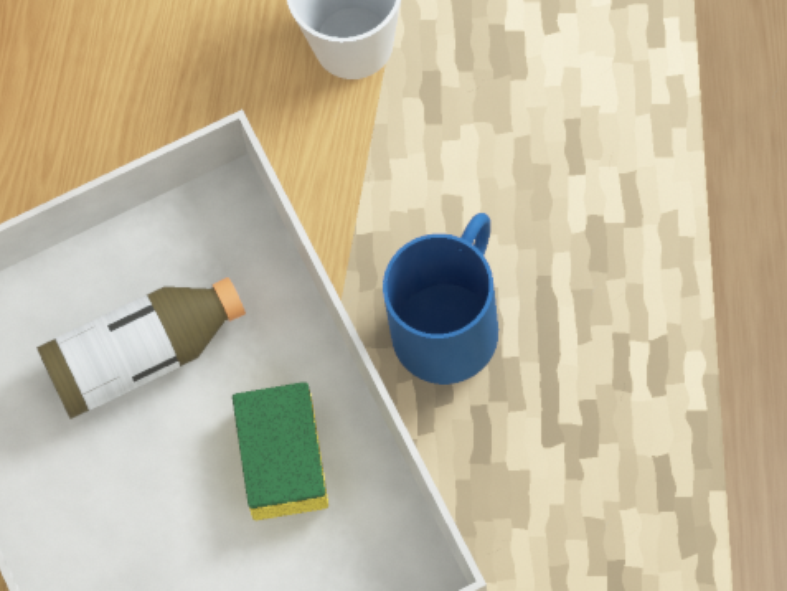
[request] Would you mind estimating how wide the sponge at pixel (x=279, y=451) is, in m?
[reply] 0.06
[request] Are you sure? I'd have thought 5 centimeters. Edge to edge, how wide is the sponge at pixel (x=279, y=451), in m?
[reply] 0.06
